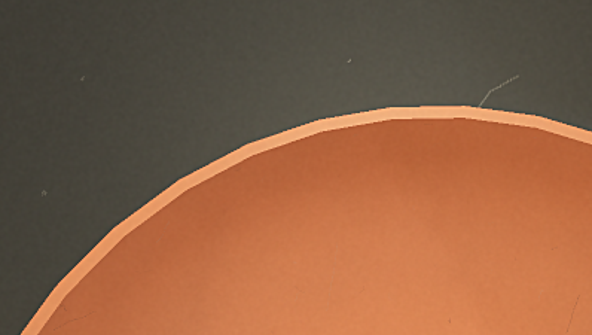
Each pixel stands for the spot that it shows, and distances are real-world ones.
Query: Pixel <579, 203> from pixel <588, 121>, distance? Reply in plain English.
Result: Measured point to point, pixel <579, 203> and pixel <588, 121> are 5cm apart.
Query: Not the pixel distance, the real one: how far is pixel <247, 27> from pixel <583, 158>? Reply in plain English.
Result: In the real scene, pixel <247, 27> and pixel <583, 158> are separated by 12cm, point to point.
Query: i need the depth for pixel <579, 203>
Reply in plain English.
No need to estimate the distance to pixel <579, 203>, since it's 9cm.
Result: Along the camera's viewing axis, pixel <579, 203> is 9cm out.
